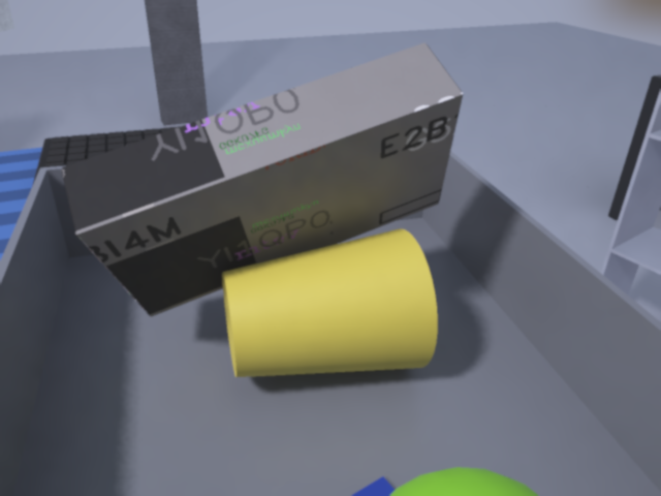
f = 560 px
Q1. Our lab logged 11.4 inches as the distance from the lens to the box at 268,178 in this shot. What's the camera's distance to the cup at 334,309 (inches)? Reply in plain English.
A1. The camera is 12.5 inches from the cup at 334,309.

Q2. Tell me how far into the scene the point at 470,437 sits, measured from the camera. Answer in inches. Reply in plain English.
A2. That's 12.9 inches.

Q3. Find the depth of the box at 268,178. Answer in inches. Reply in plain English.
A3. According to the information above, 11.4 inches.

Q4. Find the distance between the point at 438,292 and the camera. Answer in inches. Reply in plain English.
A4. It's 17.8 inches away.

